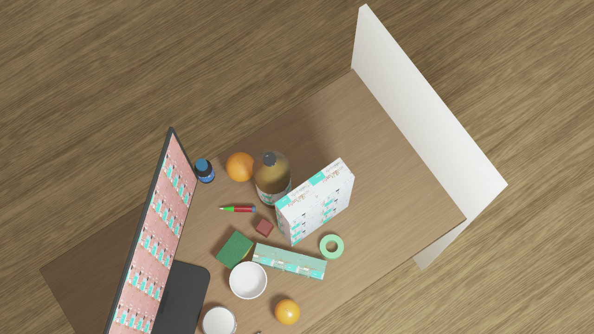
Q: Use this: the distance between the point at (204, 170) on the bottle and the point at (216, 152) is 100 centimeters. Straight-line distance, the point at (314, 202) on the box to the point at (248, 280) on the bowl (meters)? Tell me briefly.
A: Straight line: 0.36 m.
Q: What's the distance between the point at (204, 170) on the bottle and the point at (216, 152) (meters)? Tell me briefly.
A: 1 m, as you mentioned.
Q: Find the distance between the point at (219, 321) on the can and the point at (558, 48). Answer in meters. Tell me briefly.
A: Straight line: 1.89 m.
